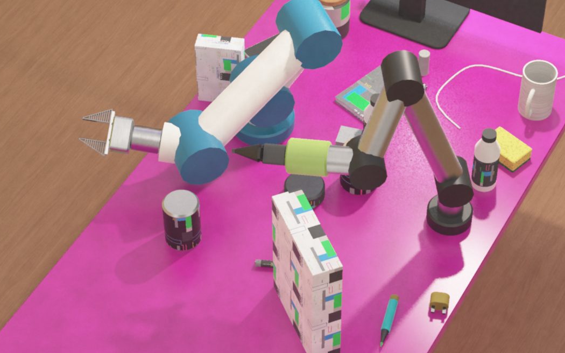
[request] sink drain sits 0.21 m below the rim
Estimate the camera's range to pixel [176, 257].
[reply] 3.21 m
